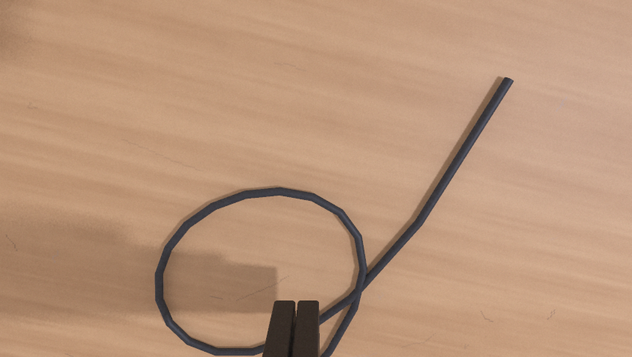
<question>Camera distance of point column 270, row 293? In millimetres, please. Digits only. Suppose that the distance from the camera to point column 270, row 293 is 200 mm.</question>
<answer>200</answer>
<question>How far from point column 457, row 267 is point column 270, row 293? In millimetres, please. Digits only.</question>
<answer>111</answer>
